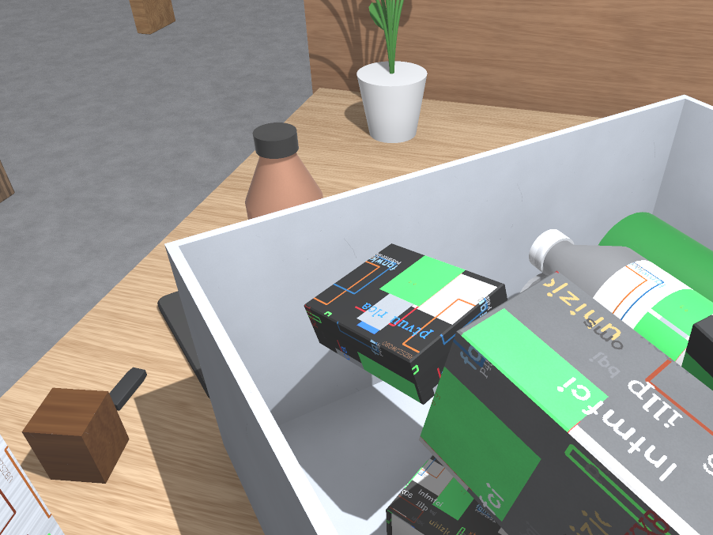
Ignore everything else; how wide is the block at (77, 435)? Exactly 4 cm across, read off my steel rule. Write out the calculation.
Physical size = 4.0 cm (your figure)
Answer: 4.0 cm
